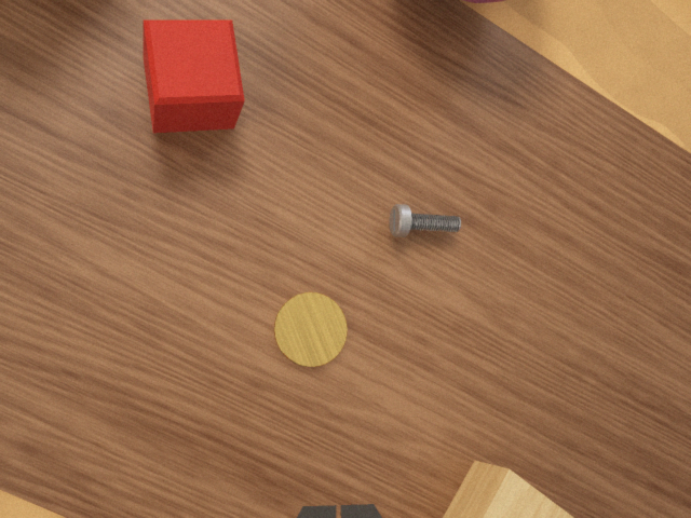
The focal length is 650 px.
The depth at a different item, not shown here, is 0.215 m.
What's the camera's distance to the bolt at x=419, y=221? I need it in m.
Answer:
0.226
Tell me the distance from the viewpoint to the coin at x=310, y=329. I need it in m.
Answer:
0.214
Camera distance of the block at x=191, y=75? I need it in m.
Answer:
0.191
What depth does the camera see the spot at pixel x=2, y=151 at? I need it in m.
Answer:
0.196
